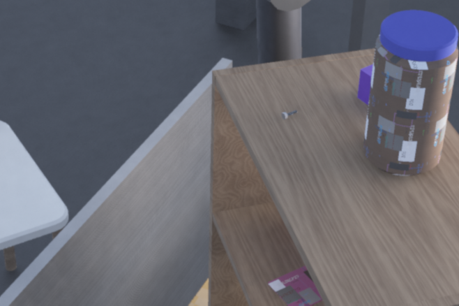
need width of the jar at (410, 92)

75 millimetres

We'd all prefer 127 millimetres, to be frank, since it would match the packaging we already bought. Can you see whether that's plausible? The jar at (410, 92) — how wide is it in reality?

75 millimetres

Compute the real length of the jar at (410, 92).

158 millimetres

